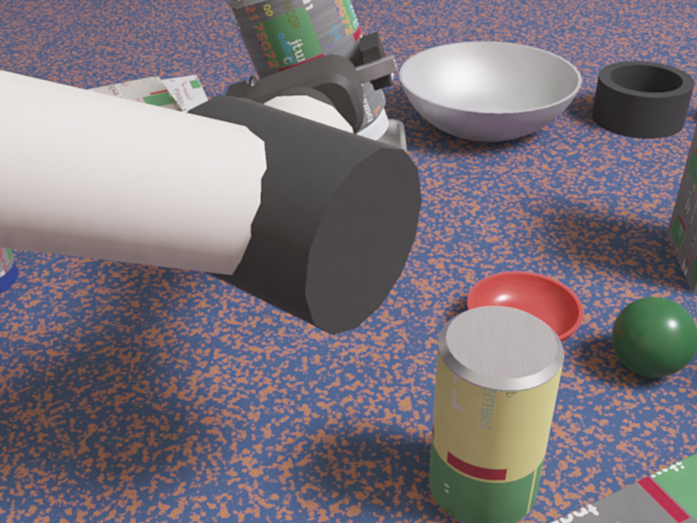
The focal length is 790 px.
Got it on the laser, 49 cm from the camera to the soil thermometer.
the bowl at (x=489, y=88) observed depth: 95 cm
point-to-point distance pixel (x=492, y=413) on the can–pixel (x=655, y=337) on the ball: 18 cm
